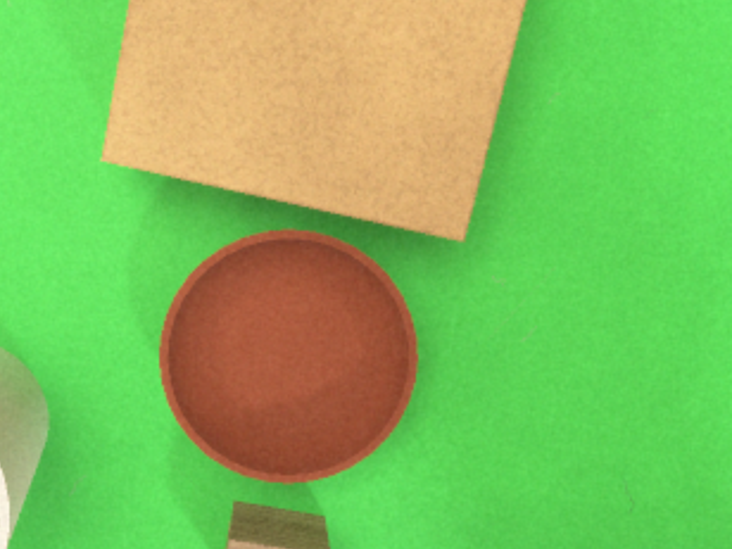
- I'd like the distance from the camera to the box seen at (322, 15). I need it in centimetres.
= 26.3
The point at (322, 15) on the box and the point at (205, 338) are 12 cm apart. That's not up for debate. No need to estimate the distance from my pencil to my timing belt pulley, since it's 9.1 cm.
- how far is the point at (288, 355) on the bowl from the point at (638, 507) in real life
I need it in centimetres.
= 15.1
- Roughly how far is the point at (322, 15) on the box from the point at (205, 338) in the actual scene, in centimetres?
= 12
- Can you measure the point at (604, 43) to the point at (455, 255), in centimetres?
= 9
